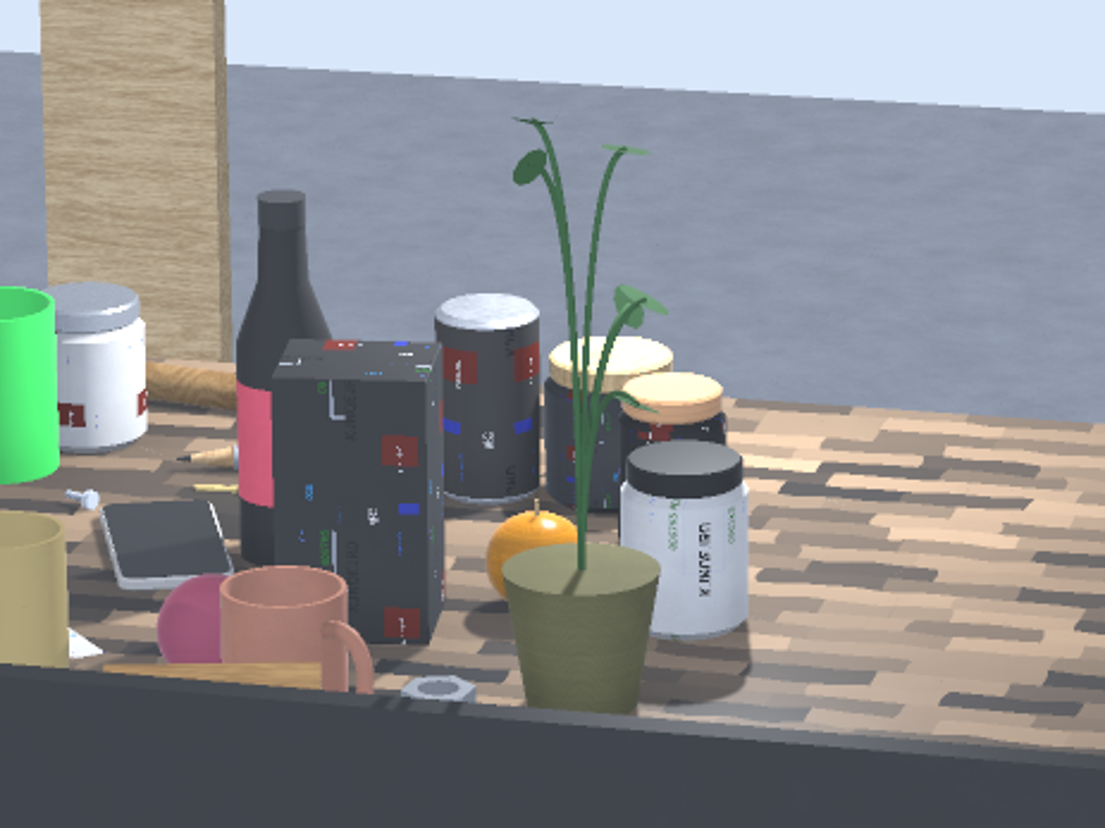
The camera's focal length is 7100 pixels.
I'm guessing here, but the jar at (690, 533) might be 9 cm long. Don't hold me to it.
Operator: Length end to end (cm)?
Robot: around 12 cm
